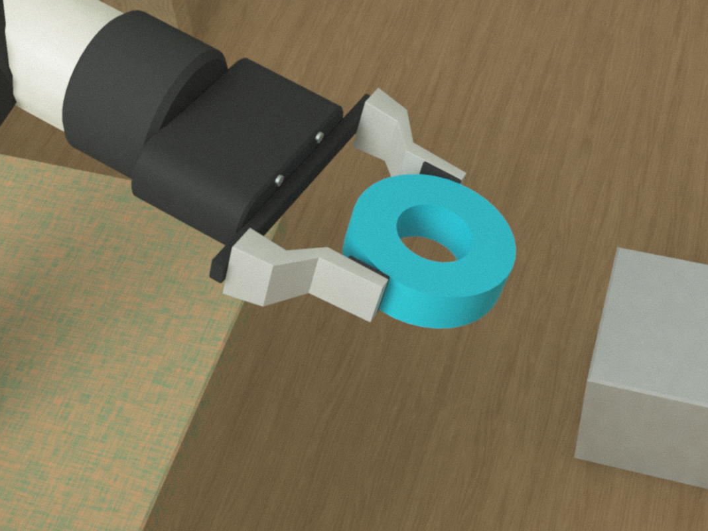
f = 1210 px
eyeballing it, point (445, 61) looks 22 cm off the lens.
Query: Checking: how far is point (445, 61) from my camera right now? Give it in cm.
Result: 240.7cm
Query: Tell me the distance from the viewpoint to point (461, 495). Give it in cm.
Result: 182.7cm
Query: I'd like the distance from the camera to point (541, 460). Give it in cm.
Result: 185.4cm
